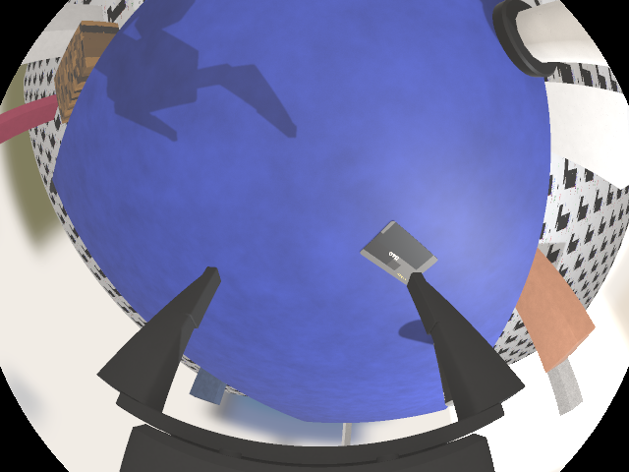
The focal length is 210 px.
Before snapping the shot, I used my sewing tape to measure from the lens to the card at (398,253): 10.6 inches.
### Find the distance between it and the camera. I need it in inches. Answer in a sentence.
The card at (398,253) has a depth from the camera of 10.6 inches.

